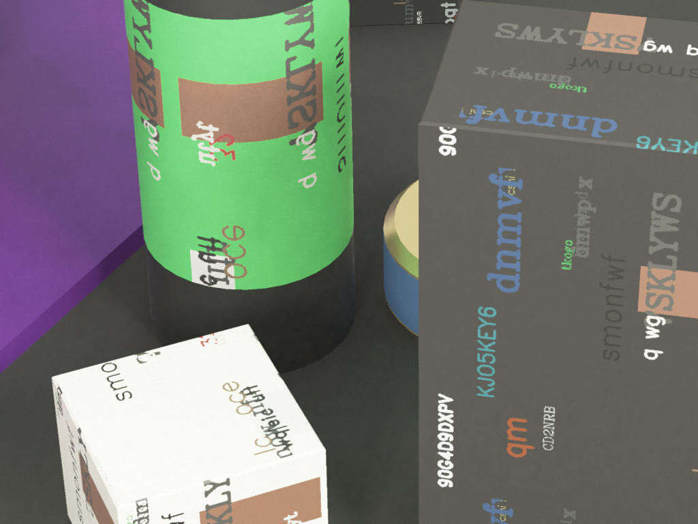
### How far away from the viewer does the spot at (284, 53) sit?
810 millimetres

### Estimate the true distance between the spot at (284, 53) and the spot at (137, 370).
114 millimetres

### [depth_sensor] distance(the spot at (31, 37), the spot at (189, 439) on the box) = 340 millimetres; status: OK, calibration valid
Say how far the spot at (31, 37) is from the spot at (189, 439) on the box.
340 millimetres

